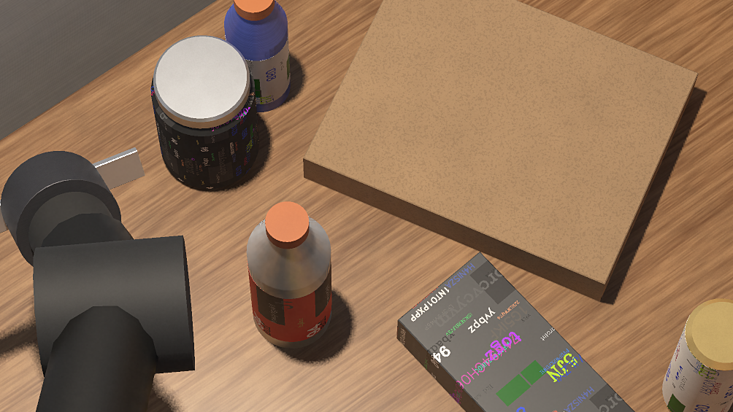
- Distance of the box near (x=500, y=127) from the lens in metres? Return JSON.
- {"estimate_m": 1.79}
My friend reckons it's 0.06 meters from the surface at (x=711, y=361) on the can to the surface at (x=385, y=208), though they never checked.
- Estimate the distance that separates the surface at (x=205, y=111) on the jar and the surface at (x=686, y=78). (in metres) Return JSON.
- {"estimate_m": 0.38}
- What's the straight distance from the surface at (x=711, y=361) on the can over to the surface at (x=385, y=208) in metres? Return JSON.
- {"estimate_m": 0.3}
